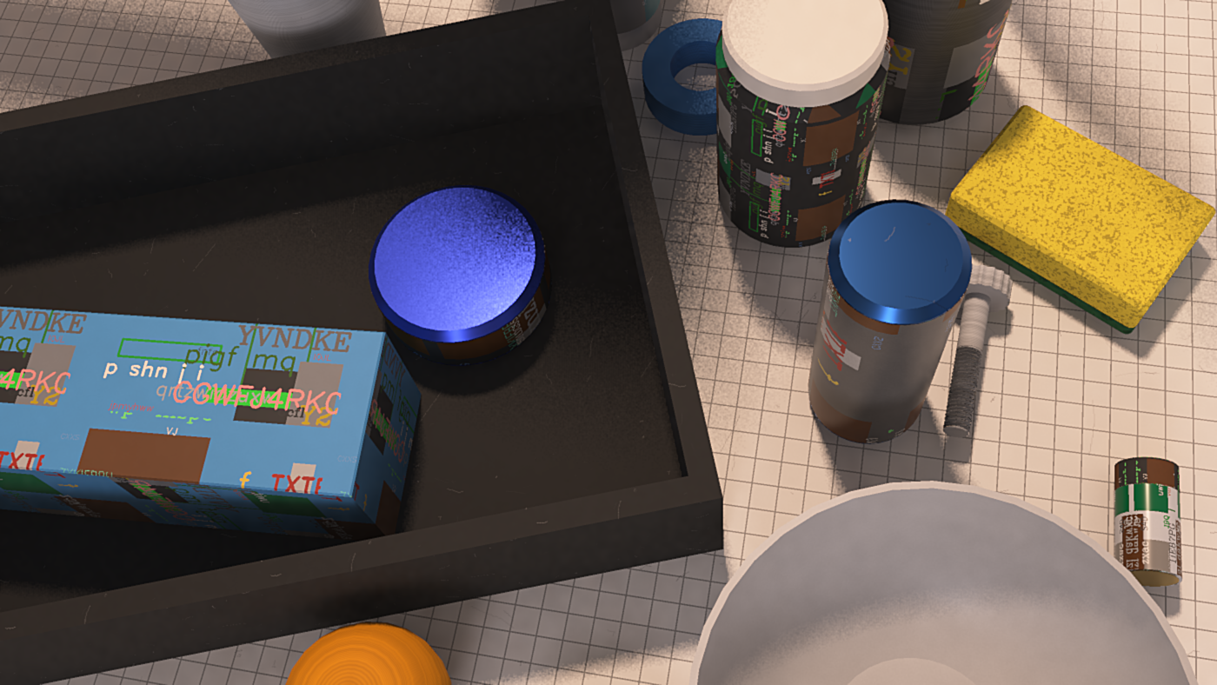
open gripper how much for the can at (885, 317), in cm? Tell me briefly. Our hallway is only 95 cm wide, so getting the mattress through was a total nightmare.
For the can at (885, 317), the width is 5.2 cm.

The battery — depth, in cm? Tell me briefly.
The battery is at a depth of 51.9 cm.

